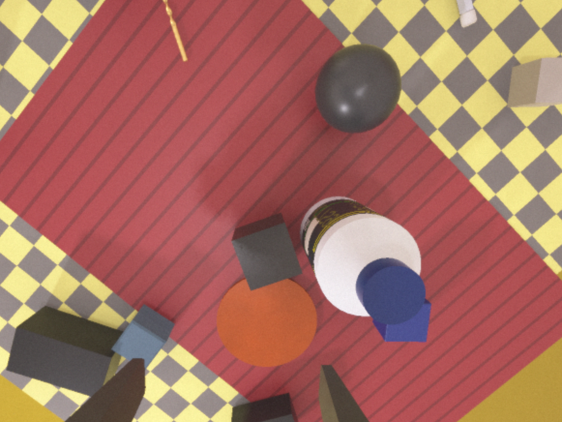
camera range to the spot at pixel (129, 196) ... 28.3 cm
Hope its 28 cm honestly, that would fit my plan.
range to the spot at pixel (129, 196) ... 28.3 cm
